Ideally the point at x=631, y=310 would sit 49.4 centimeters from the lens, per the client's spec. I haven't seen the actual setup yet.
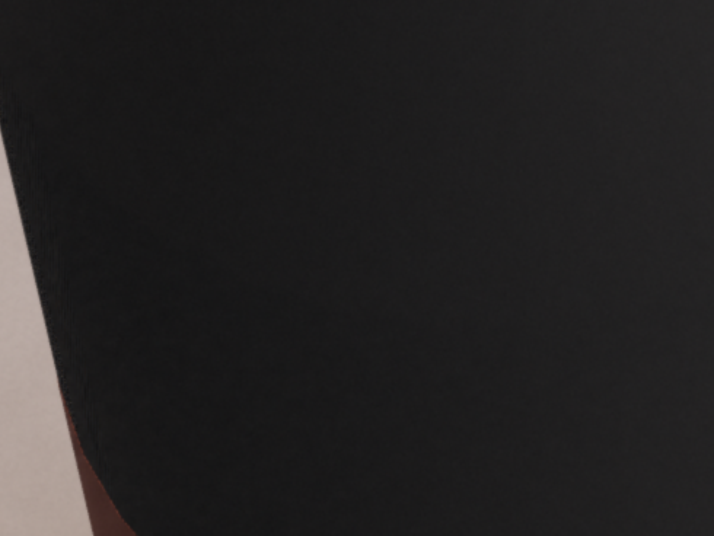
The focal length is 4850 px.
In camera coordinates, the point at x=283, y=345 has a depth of 39.2 centimeters.
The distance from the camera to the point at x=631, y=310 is 38.2 centimeters.
